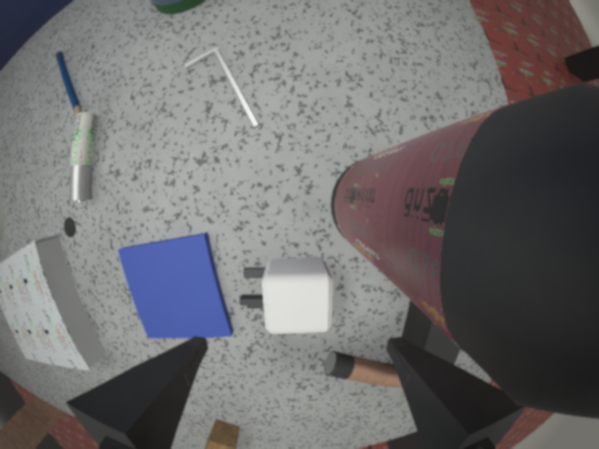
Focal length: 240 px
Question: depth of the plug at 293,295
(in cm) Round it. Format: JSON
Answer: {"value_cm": 12}

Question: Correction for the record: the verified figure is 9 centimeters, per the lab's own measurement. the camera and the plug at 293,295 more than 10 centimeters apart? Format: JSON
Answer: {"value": false}

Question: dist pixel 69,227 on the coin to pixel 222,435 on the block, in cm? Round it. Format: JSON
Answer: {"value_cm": 18}

